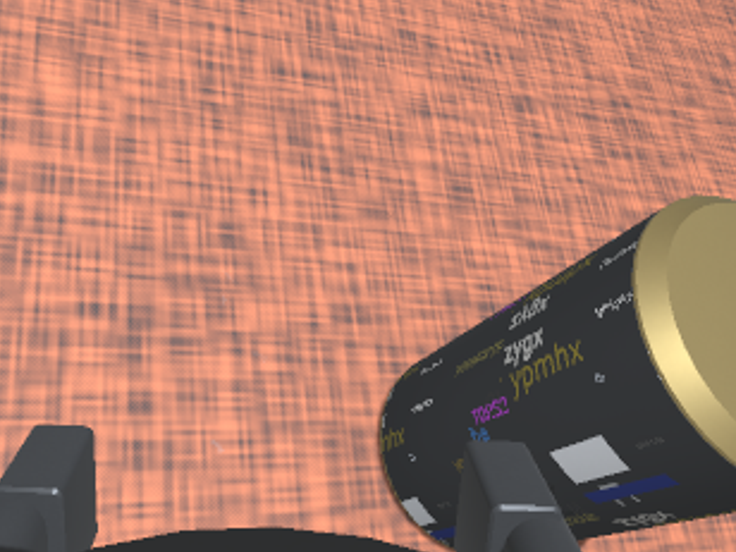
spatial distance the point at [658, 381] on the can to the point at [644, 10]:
32.5 cm
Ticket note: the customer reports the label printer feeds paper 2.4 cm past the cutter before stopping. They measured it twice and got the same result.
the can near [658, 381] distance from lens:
15.9 cm
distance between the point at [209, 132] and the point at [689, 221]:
16.6 cm
